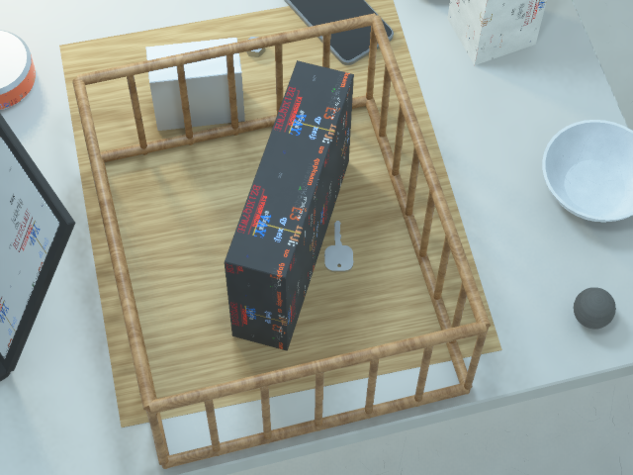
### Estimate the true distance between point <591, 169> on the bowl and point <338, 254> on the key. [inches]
10.9 inches.

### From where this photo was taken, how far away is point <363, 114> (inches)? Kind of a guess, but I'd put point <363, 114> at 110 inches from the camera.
55.5 inches.

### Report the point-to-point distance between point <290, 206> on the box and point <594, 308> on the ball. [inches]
12.3 inches.

